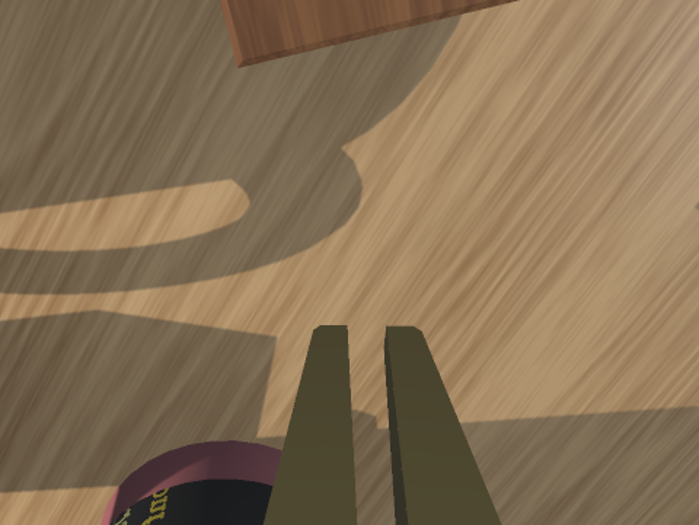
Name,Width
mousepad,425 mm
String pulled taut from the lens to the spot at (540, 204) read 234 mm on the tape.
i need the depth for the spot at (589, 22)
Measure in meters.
0.214
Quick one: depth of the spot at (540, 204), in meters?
0.234
